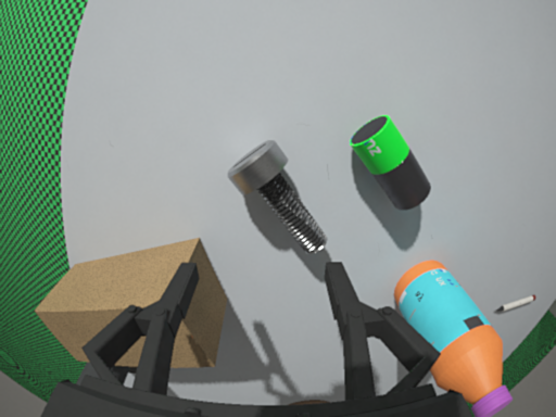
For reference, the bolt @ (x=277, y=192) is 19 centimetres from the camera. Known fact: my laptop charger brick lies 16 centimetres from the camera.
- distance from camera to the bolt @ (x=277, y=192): 19 centimetres
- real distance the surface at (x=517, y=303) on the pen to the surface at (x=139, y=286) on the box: 55.6 centimetres
